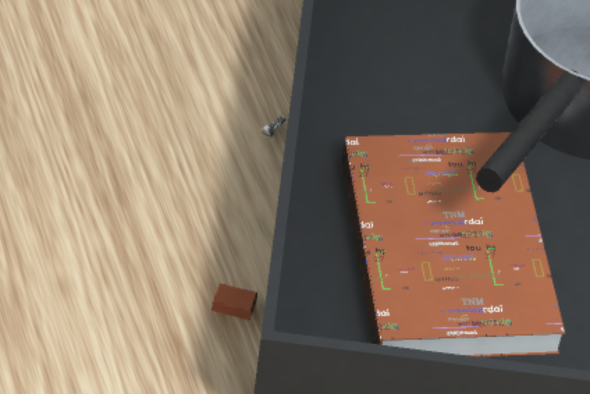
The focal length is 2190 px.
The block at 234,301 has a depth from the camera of 175 cm.
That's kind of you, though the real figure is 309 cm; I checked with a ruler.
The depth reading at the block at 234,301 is 309 cm.
